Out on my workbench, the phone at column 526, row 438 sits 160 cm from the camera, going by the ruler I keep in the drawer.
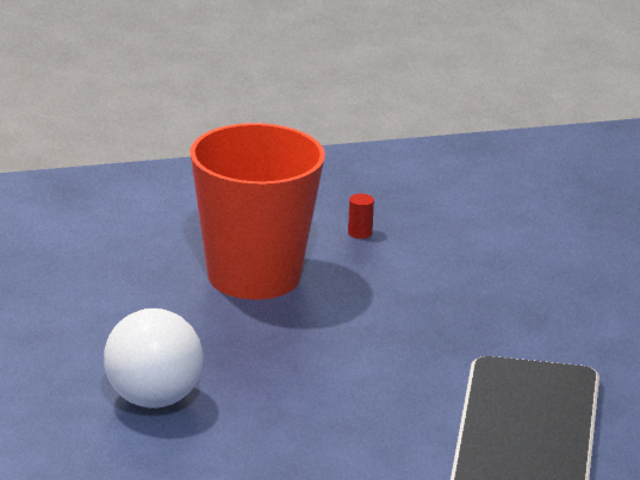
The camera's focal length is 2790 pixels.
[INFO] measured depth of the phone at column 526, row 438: 160 cm.
